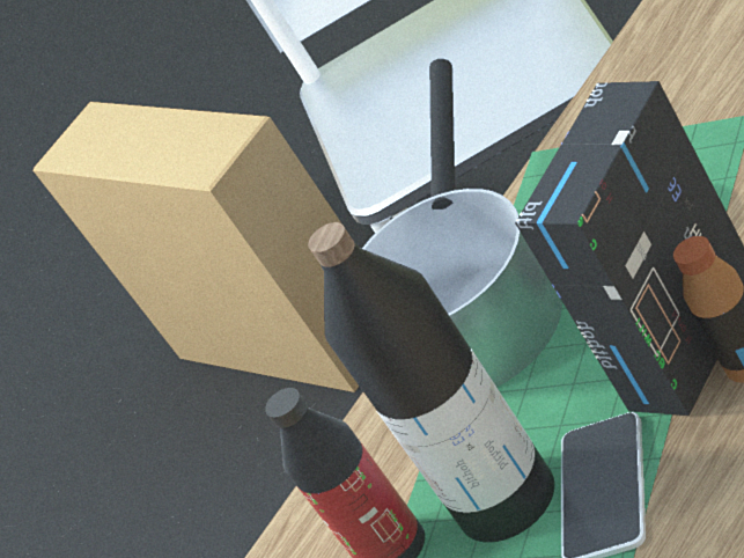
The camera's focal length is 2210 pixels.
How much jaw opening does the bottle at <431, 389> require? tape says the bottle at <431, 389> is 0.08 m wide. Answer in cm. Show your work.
True size = 8.0 cm, as given
No estimate is needed, so the answer is 8.0 cm.
